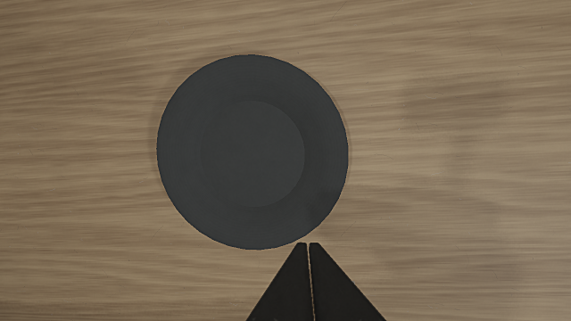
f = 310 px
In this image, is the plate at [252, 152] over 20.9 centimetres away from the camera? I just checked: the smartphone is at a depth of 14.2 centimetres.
yes

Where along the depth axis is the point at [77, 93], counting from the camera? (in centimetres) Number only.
29.9

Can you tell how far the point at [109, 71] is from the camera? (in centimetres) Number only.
29.2

